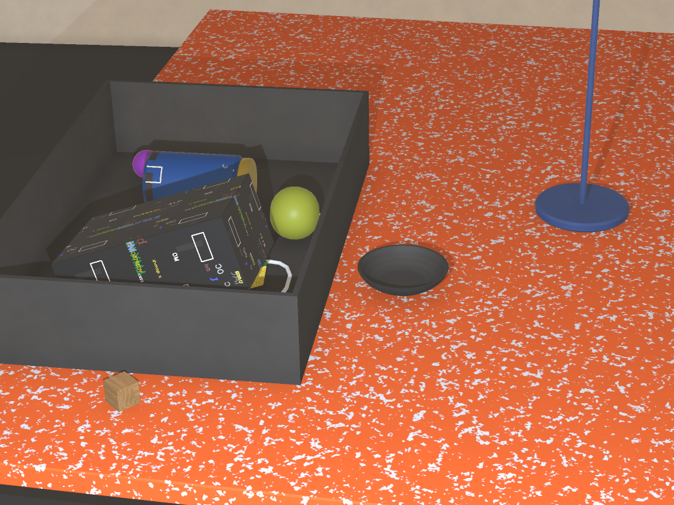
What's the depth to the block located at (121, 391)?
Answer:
~1.66 m
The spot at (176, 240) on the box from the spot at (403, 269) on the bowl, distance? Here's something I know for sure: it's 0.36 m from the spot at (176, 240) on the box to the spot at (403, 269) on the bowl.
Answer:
0.36 m
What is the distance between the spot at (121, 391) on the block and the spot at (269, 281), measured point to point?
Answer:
~0.32 m
